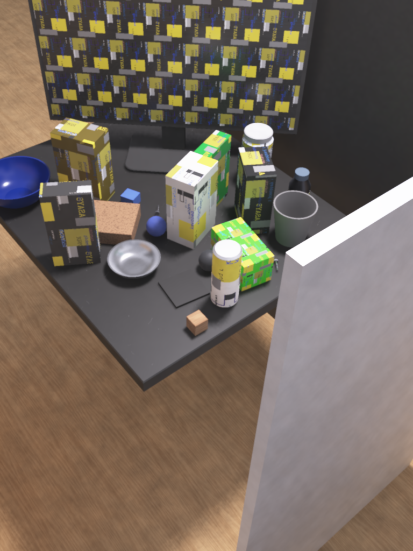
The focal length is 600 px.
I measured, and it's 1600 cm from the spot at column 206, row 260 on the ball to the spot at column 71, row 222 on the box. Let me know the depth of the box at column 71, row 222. 113.9 cm
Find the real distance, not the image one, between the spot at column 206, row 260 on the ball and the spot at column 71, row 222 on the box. 1600 cm can't be right. It looks like about 26.8 cm.
